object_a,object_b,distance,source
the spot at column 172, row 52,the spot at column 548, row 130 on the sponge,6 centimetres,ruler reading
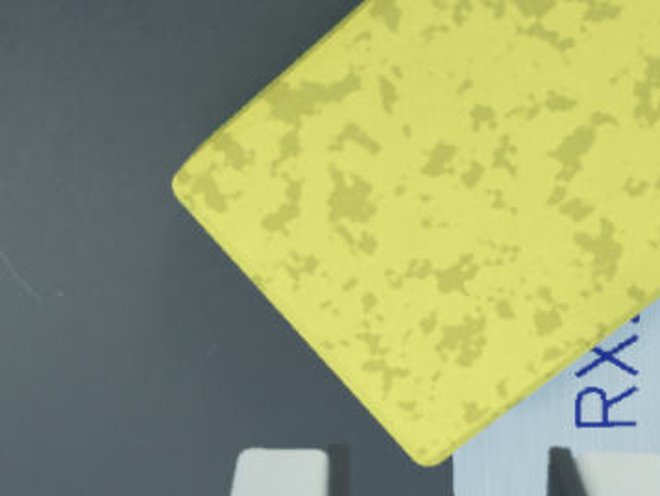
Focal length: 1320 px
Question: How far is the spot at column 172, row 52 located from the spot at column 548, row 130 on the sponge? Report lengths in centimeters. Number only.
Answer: 6

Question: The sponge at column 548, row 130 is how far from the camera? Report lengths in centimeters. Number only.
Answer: 16.9

